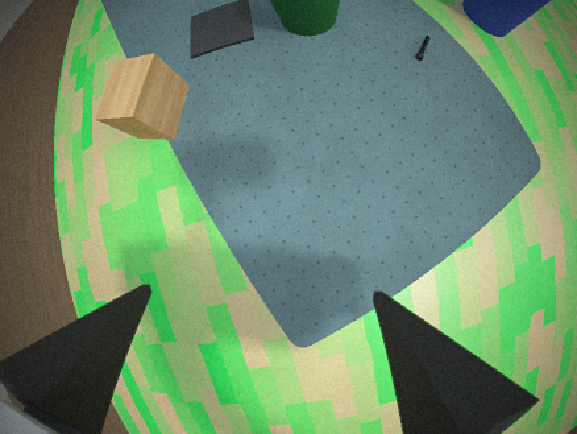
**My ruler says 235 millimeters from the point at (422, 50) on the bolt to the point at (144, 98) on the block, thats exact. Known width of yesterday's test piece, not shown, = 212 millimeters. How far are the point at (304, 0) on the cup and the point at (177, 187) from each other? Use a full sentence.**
The straight-line distance between the point at (304, 0) on the cup and the point at (177, 187) is 187 millimeters.

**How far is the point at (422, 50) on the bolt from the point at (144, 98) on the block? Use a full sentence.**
The distance from the point at (422, 50) on the bolt to the point at (144, 98) on the block is 235 millimeters.

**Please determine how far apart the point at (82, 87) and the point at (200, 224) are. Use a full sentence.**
The segment joining the point at (82, 87) and the point at (200, 224) has a length of 276 millimeters.

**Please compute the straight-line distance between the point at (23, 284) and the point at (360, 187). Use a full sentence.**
From the point at (23, 284) to the point at (360, 187) it is 2738 millimeters.

